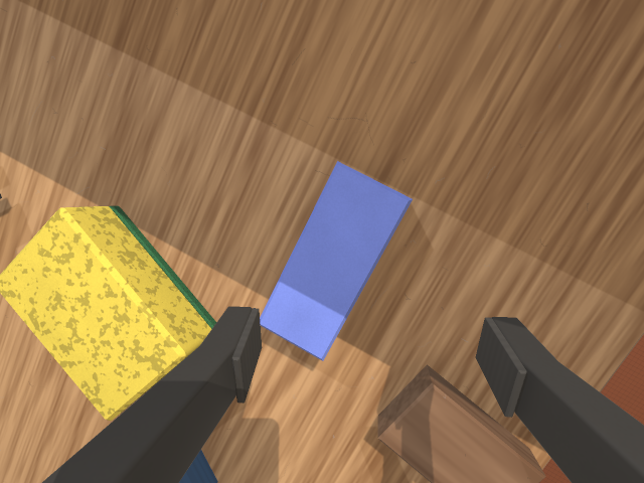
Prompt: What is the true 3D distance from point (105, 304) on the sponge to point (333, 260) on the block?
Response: 10 centimeters.

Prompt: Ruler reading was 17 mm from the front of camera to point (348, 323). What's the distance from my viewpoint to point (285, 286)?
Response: 15 centimeters.

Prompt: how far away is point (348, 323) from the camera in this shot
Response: I think there's been a mix-up: it looks like 17 centimeters, not 17 mm.

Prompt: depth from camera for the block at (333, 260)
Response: 15 centimeters.

